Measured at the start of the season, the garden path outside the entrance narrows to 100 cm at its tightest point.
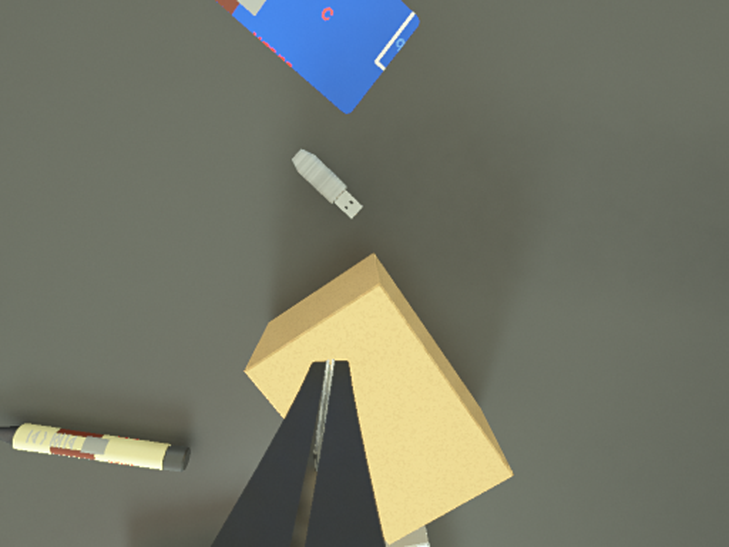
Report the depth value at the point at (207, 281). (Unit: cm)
23.1 cm.
